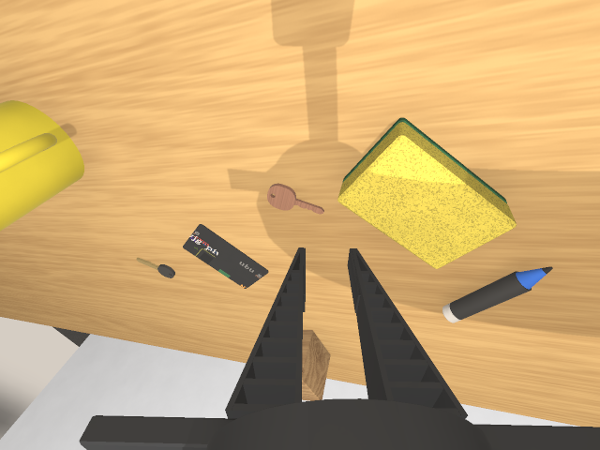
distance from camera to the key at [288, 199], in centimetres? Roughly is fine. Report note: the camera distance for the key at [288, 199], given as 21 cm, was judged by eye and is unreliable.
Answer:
~23 cm
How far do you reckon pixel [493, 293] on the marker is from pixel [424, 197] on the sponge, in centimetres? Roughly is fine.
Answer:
~12 cm
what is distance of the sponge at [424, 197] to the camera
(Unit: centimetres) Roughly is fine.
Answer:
~17 cm
